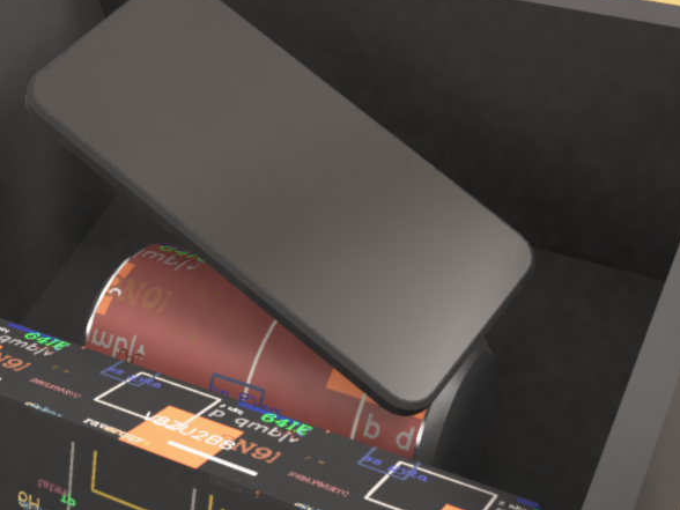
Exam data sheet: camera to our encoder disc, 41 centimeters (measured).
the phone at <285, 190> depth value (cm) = 35.6
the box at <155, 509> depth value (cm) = 30.9
